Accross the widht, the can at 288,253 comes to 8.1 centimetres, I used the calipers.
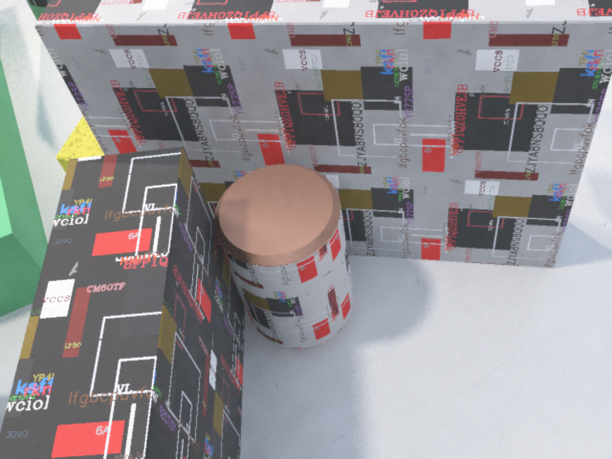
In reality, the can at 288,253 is 8.1 centimetres wide.
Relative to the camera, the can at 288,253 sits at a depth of 42 centimetres.
